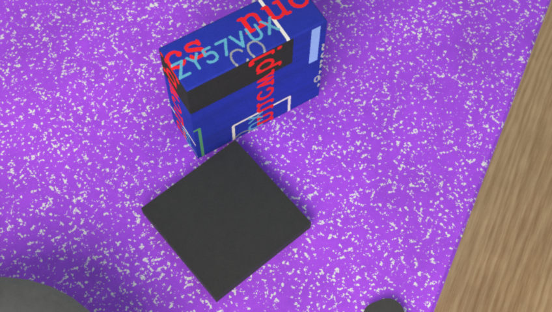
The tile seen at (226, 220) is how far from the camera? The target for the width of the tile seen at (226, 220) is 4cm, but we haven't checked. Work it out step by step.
Real size ≈ 6.5 cm
Edge pixels: (178, 255), (272, 180)
Size in pixels = √((272 − 178)² + (255 − 180)²) = 120 px
Focal length ≈ 830 px
Distance = focal length × real size ÷ size in pixels = 830 × 6.5 ÷ 120 = 45.0 cm
